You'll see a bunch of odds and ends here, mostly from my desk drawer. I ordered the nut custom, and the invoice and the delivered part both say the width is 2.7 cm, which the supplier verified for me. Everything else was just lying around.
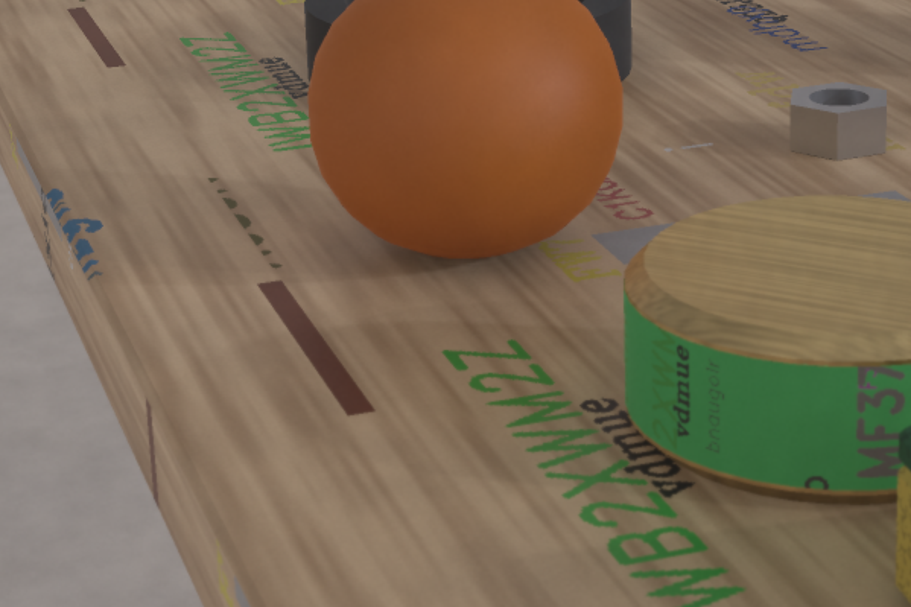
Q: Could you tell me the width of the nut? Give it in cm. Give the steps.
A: True size = 2.7 cm (as stated)
Answer: 2.7 cm
